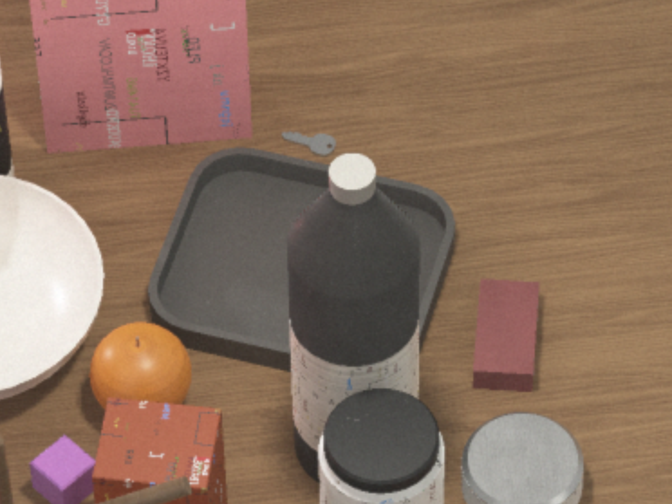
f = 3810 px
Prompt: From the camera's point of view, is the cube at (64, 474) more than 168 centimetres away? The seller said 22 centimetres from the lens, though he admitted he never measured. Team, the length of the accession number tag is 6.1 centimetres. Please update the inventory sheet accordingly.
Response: yes

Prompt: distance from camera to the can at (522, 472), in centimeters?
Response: 264

